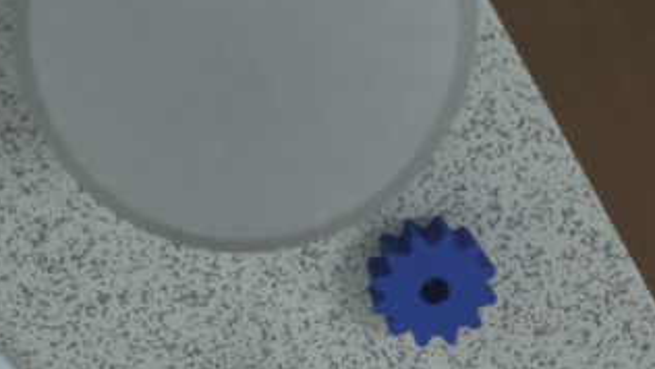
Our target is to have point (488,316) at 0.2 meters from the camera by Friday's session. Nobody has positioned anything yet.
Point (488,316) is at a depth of 0.278 meters.
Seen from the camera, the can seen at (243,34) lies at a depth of 0.137 meters.
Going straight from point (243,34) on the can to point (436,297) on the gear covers 0.145 meters.
